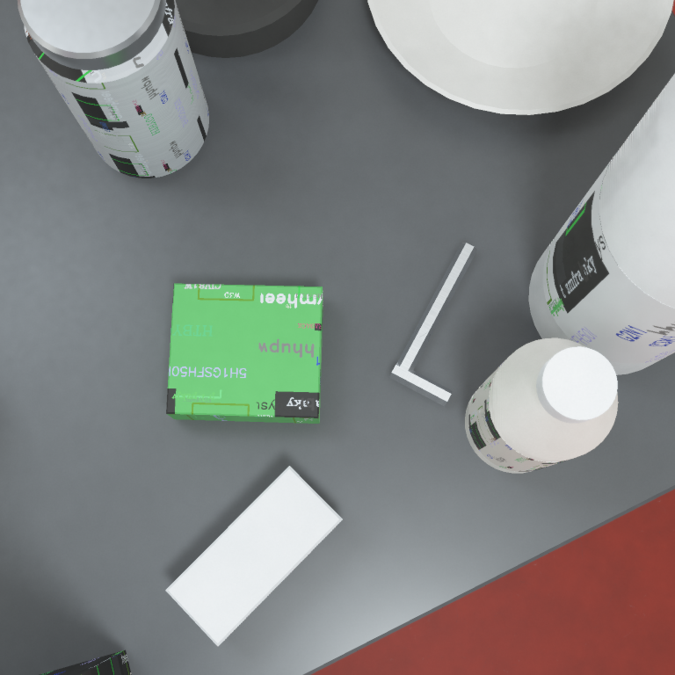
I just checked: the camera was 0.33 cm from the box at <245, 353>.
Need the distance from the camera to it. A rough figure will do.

0.33 cm can't be right. It looks like about 53 cm.

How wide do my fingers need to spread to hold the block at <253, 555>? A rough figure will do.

4 cm

